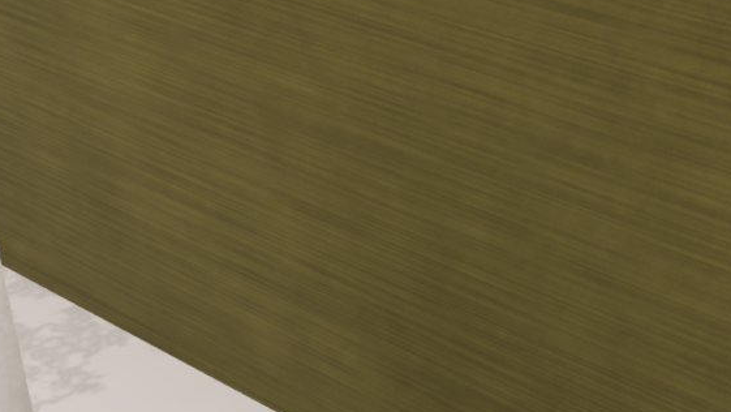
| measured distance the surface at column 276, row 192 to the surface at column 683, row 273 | 14cm |
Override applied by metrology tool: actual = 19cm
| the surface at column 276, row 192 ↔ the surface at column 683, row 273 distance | 19cm |
